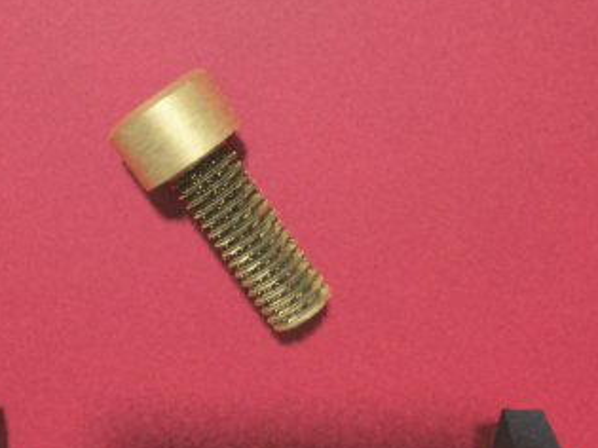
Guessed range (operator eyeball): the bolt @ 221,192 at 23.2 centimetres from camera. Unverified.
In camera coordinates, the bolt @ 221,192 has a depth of 12.3 centimetres.
